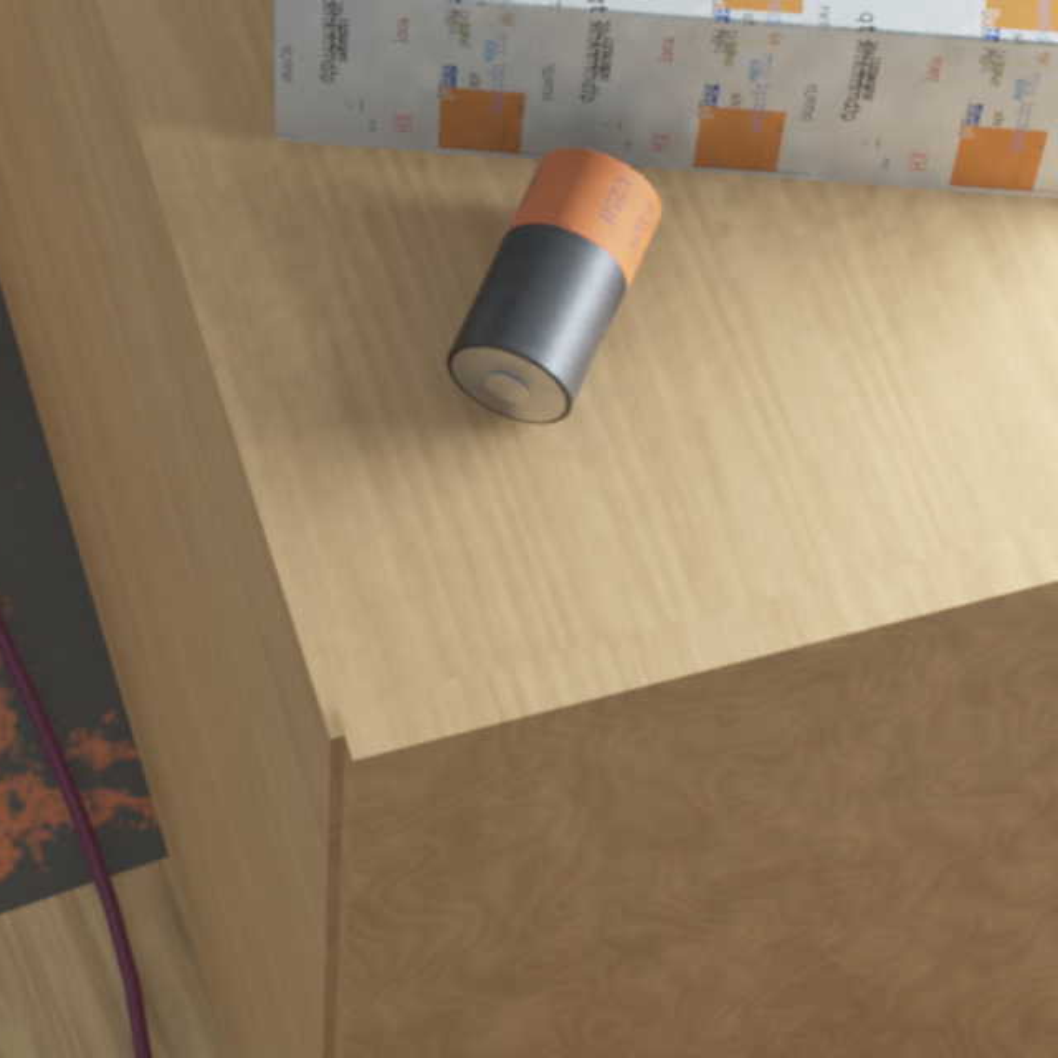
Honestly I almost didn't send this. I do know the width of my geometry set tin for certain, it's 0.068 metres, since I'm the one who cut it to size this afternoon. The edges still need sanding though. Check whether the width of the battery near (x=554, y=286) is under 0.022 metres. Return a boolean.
false
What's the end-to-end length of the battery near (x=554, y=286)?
approx. 0.068 metres
